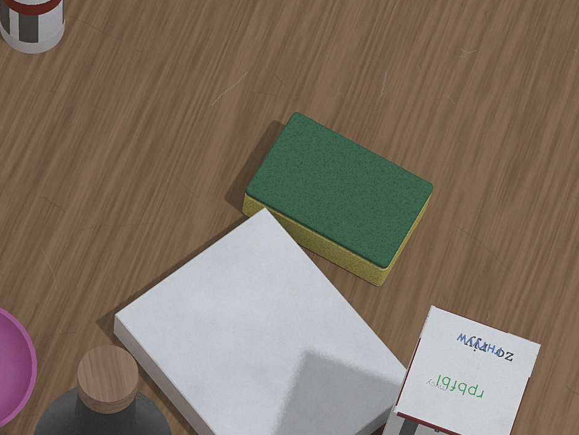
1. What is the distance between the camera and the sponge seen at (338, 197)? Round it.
Approximately 5 ft.
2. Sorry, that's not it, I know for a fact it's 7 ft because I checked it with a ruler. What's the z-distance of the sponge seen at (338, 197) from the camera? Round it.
That's given as 7 ft.
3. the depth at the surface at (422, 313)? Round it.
The camera is 7 ft from the surface at (422, 313).
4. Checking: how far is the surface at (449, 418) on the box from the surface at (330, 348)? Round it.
1 ft
